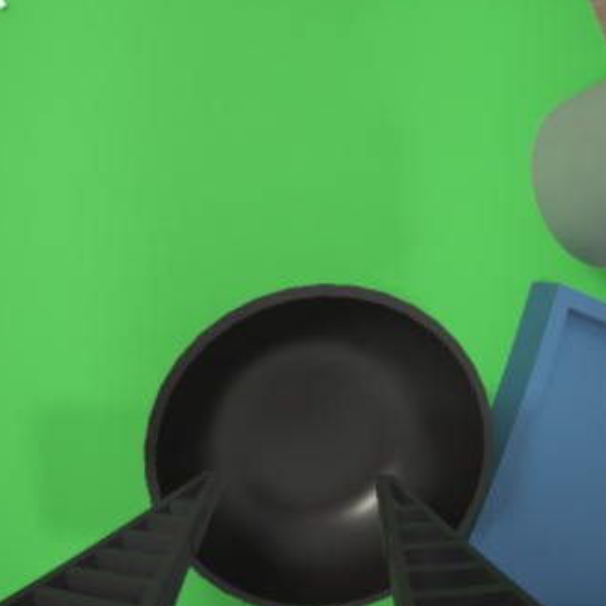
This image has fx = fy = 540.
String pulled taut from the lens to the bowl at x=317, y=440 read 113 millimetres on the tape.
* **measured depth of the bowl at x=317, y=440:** 113 millimetres
